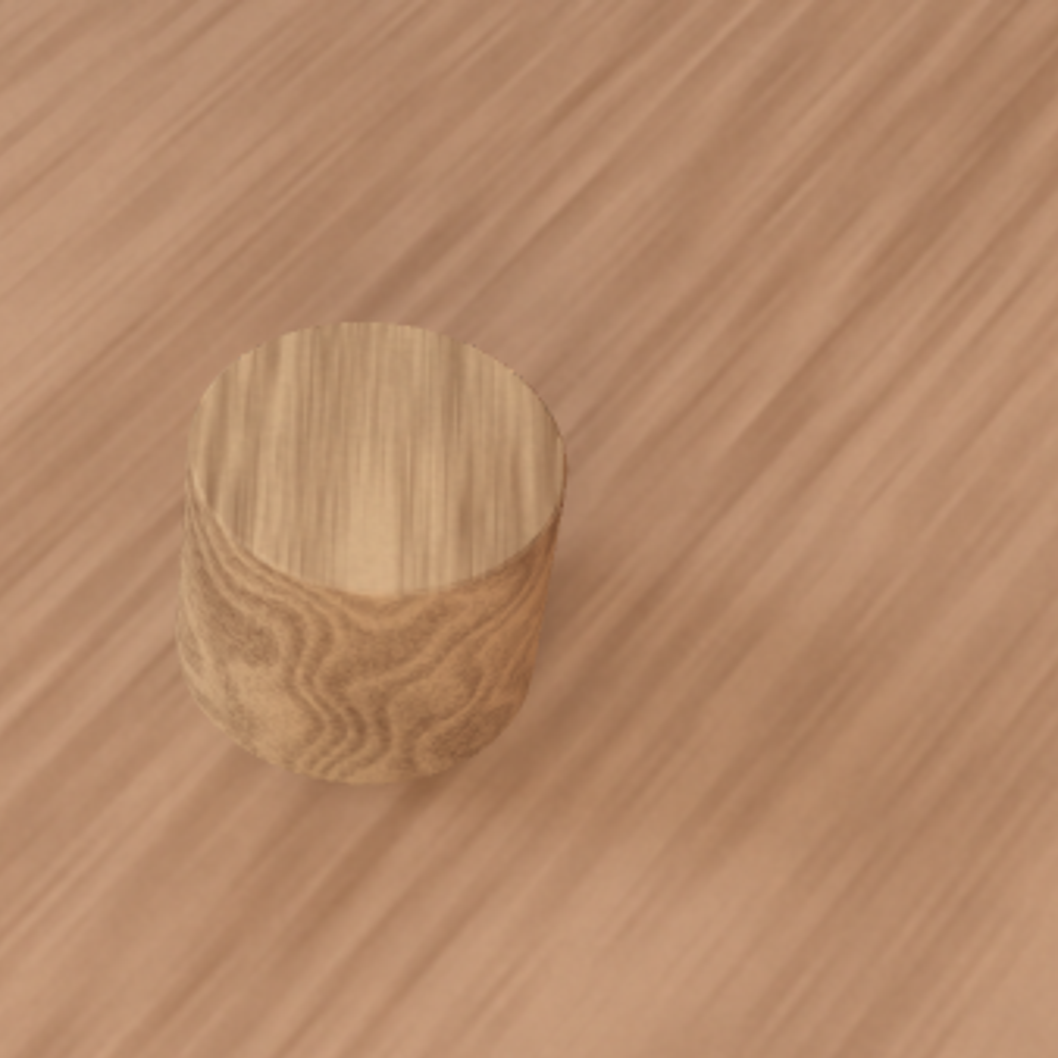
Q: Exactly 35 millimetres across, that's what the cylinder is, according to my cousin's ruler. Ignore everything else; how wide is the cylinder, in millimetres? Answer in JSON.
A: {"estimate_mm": 35}
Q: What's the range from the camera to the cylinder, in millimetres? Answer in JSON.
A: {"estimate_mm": 331}
